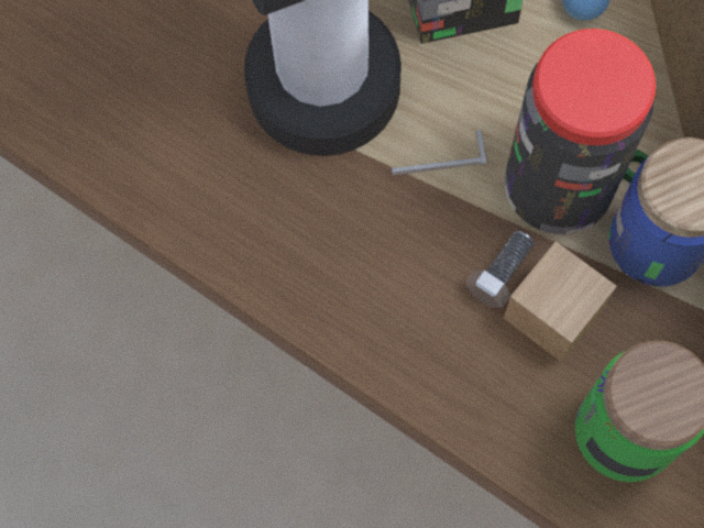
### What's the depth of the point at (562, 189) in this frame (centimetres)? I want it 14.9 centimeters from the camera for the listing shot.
About 77.1 cm.

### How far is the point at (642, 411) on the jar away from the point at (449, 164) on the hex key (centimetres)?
About 23.2 cm.

